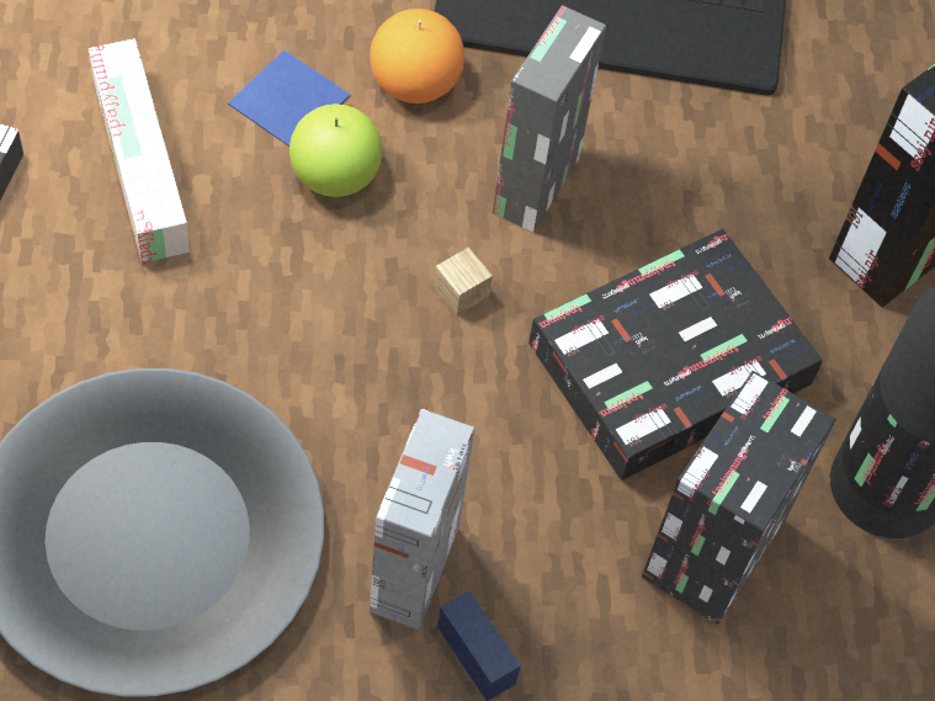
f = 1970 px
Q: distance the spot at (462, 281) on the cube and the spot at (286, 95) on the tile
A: around 0.25 metres
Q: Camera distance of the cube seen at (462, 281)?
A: around 1.56 metres
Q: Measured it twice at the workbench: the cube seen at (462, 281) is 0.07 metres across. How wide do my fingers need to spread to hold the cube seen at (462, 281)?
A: 0.07 metres
